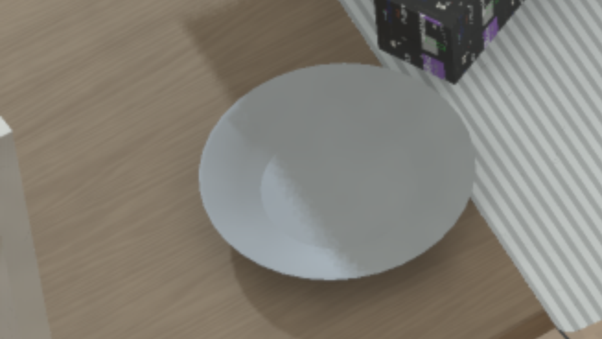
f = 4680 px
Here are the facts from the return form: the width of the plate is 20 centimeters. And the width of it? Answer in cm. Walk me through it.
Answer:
True span ≈ 20.0 cm (given)
So the width is 20.0 cm.
